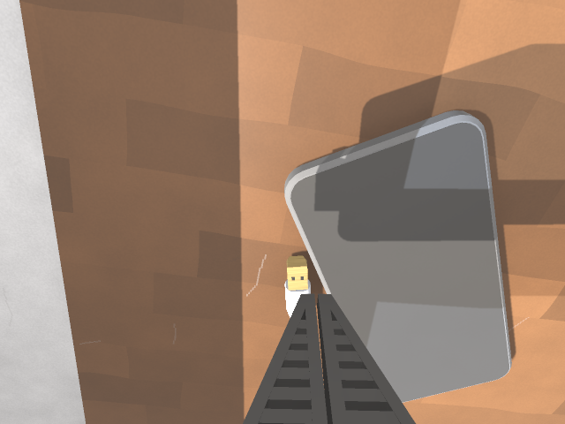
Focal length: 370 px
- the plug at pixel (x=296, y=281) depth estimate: 14.9 centimetres.
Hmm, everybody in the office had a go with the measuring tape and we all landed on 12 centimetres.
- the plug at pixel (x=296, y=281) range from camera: 12 centimetres.
